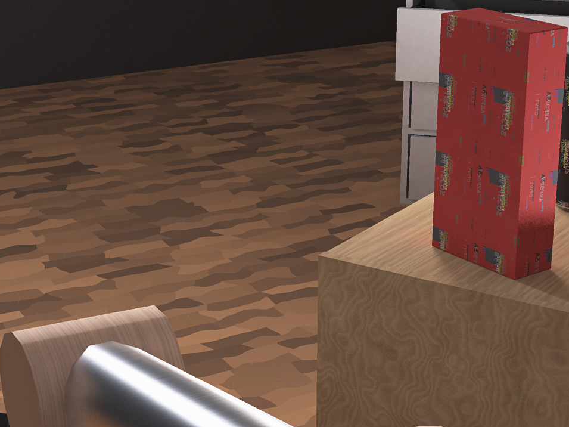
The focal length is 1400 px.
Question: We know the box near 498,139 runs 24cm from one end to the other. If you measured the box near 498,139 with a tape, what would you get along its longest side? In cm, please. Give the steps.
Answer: Physical size = 24.0 cm (your figure)
Answer: 24.0 cm
